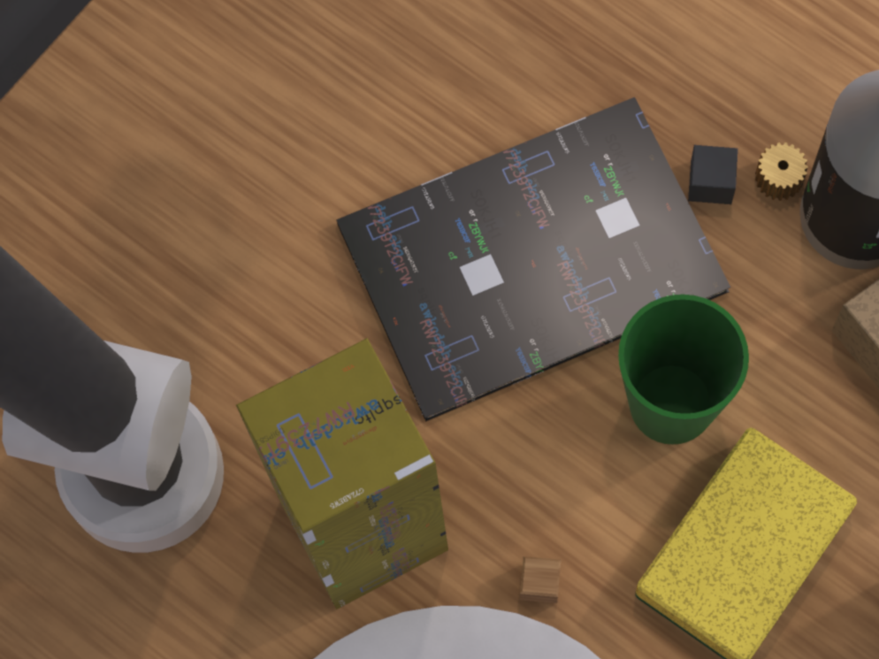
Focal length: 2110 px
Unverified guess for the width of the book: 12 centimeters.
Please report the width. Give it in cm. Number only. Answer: 13.4
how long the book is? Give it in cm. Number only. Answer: 19.5
